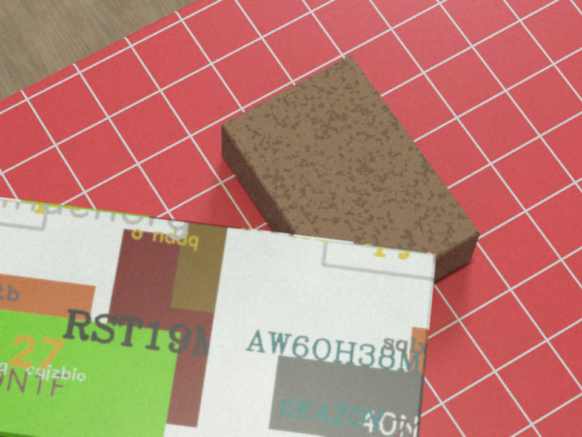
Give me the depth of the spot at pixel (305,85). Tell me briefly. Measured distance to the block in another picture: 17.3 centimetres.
Somewhere near 63.7 centimetres.

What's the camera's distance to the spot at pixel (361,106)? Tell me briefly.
Around 63.4 centimetres.

